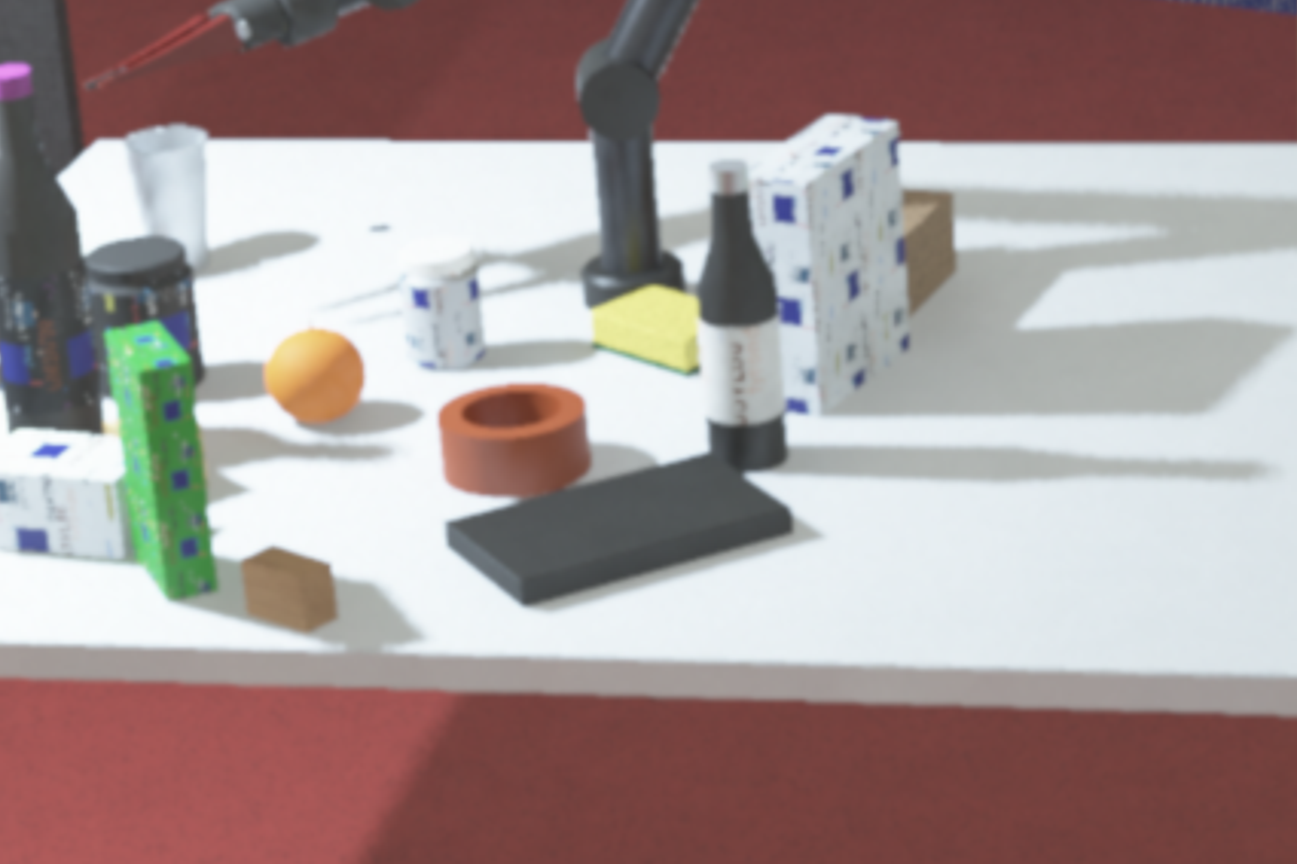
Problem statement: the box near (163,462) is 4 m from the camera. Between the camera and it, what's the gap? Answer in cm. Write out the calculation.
Distance ≈ 400.0 cm (given)
So the depth is 400.0 cm.
